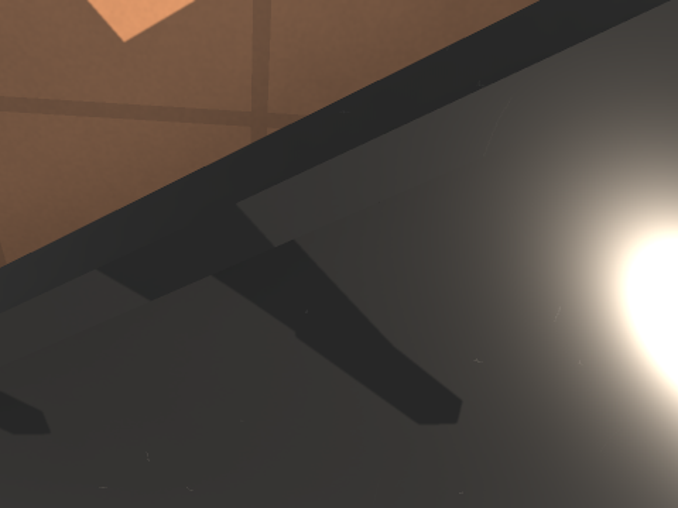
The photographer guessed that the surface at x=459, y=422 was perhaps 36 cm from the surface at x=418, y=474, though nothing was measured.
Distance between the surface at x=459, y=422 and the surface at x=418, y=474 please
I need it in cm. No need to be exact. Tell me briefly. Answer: I'd say 2 cm.
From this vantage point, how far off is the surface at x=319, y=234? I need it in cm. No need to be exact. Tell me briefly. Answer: 9 cm.
